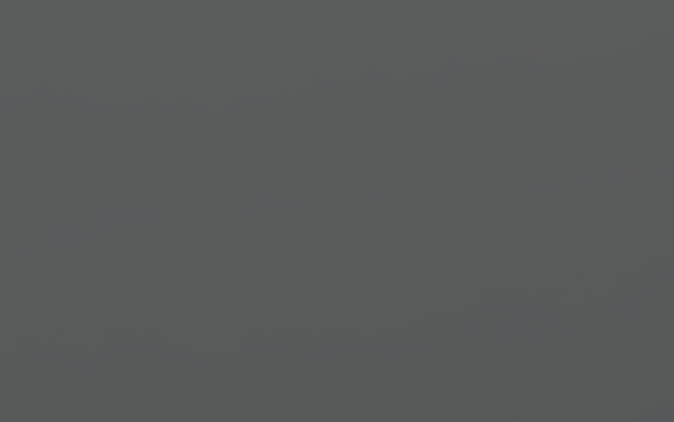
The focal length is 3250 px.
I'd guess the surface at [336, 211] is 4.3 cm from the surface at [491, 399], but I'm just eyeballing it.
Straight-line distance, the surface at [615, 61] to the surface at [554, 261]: 8.4 cm.
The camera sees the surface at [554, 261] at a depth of 105.2 cm.
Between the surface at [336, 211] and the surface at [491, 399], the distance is 10.9 cm.
